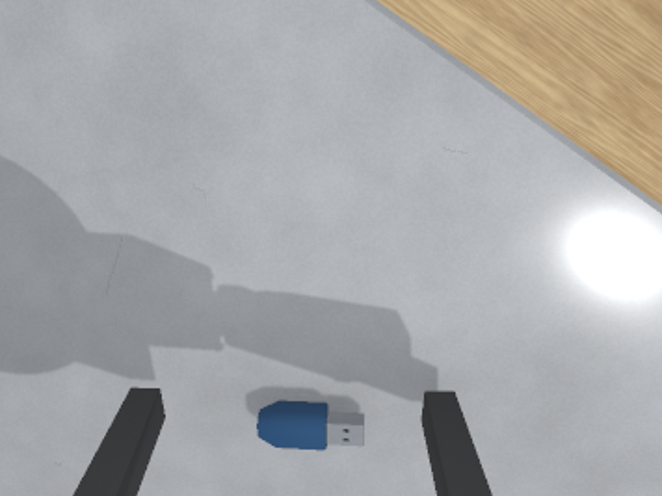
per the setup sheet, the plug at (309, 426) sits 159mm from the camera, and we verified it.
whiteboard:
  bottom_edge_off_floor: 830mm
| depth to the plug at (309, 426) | 159mm |
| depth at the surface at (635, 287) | 148mm |
